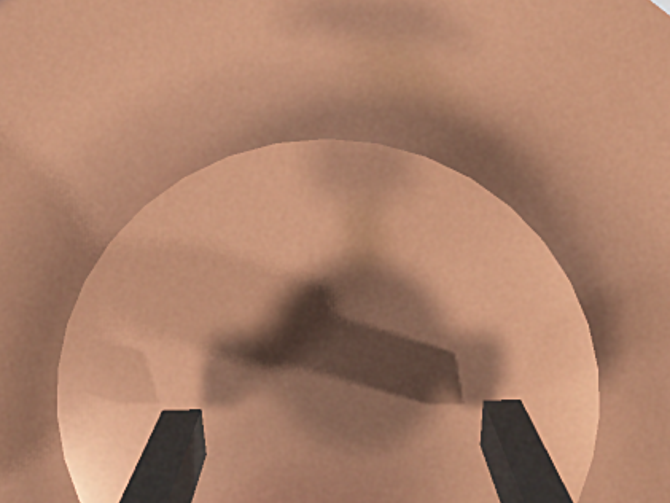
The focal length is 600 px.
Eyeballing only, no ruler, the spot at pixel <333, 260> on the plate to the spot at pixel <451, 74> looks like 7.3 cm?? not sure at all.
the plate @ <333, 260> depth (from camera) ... 14.8 cm.
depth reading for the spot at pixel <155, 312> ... 15.2 cm.
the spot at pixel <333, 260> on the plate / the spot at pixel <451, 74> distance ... 5.2 cm.
